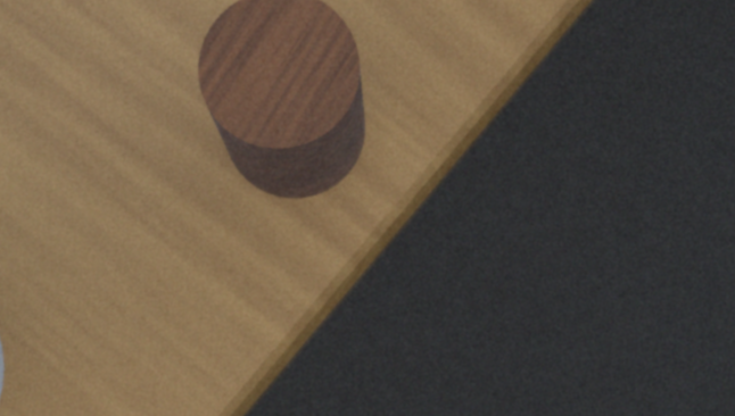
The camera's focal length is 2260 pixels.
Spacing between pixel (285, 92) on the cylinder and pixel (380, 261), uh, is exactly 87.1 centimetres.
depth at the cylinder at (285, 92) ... 44.9 centimetres
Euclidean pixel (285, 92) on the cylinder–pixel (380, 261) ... 87.1 centimetres
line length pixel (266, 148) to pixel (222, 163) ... 6.9 centimetres
